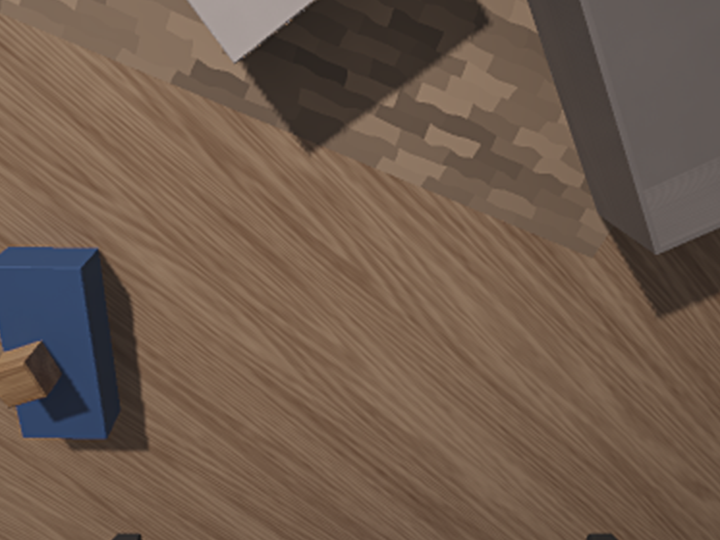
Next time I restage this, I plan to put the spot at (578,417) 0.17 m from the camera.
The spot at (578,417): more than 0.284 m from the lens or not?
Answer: Yes.
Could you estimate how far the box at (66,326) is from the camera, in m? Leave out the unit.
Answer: 0.401
